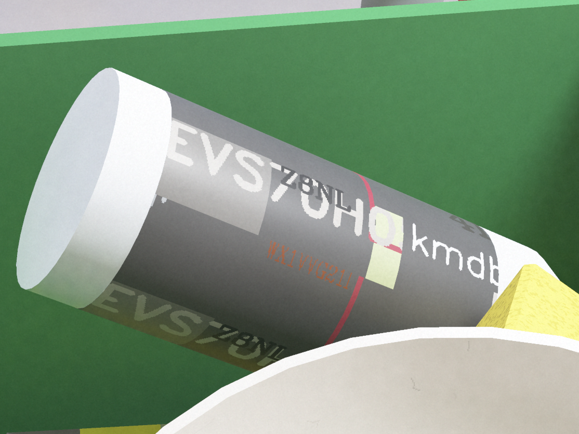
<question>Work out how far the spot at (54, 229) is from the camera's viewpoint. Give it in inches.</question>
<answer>15.5 in</answer>
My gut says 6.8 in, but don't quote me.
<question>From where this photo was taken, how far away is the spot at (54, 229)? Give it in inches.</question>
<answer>15.5 in</answer>
